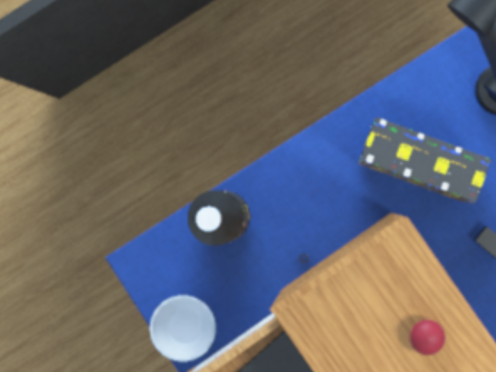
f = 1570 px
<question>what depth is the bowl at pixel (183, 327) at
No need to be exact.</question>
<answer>2.3 m</answer>
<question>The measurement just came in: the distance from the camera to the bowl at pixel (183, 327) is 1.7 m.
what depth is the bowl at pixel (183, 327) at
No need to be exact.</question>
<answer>1.7 m</answer>
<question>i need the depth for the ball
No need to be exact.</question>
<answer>1.4 m</answer>
